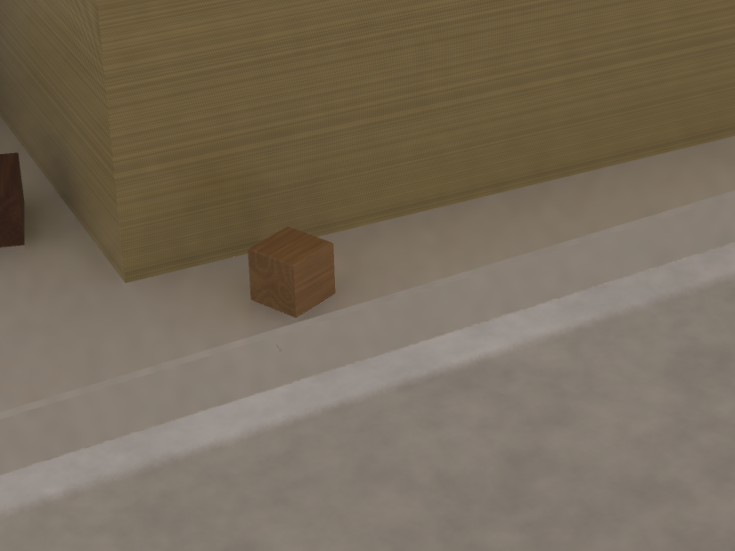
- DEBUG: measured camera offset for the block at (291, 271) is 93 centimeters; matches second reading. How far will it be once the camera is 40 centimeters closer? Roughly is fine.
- 53 centimeters
